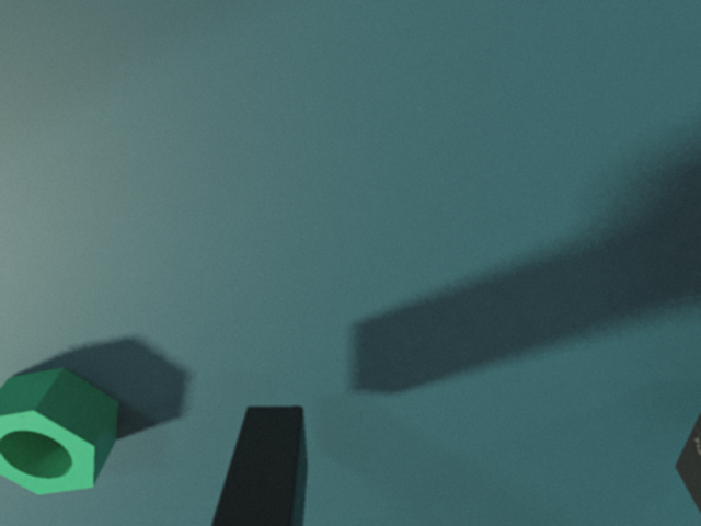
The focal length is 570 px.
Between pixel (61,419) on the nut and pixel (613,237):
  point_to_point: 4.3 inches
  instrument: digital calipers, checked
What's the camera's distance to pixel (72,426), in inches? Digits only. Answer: 4.5
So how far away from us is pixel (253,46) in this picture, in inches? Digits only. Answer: 3.3
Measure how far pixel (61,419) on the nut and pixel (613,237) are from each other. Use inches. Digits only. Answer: 4.3
